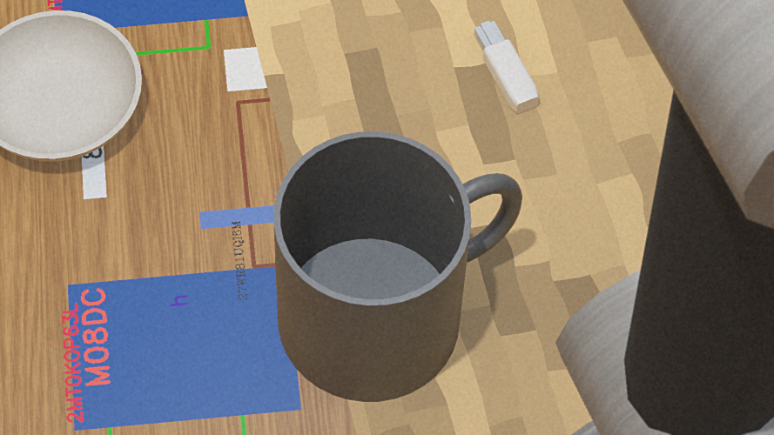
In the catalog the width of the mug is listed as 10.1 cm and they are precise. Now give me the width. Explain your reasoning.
Real size = 10.1 cm (given)
There's nothing to calculate: the width is 10.1 cm.
